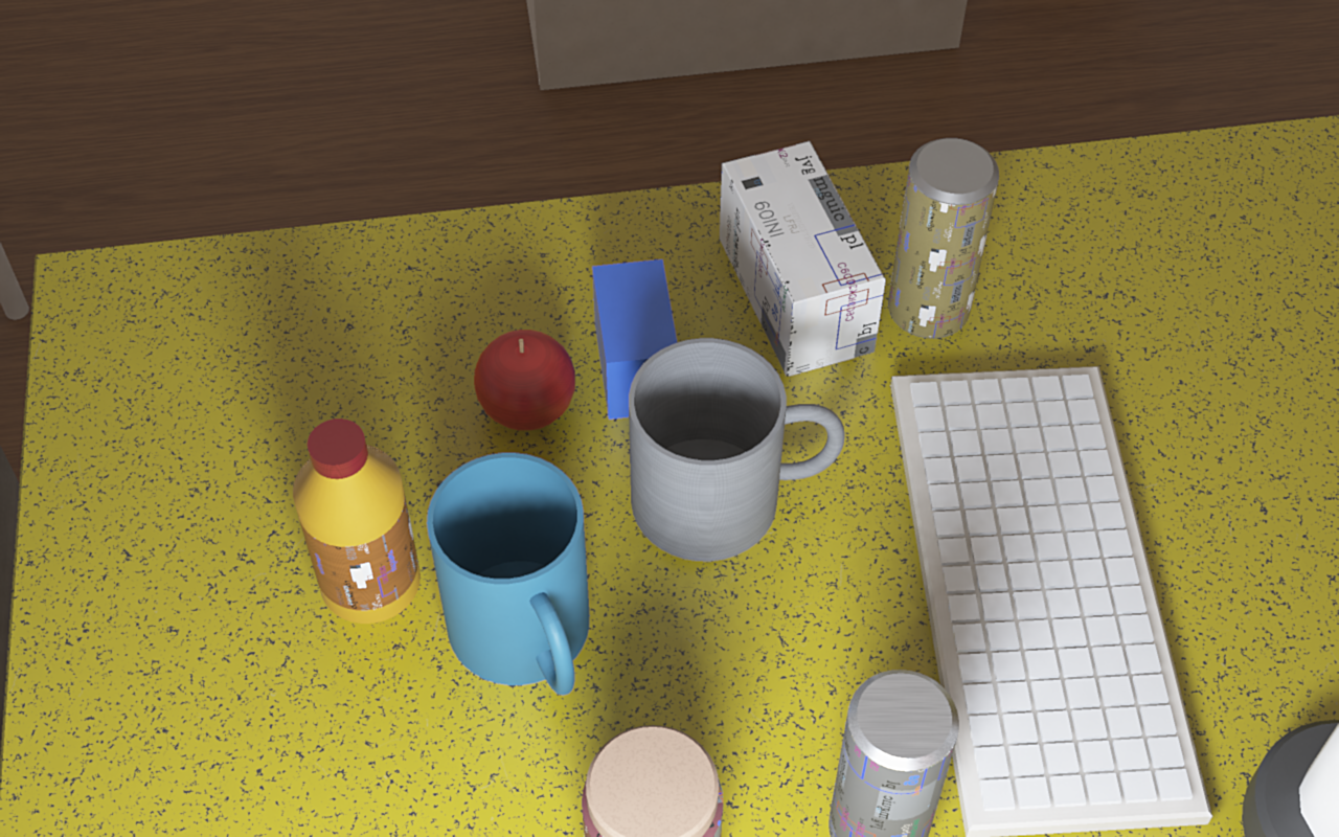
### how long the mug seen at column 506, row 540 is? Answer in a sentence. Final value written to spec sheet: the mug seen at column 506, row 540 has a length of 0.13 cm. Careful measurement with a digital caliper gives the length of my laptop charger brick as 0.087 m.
About 0.133 m, going by the photo. Is 0.13 cm a typo?

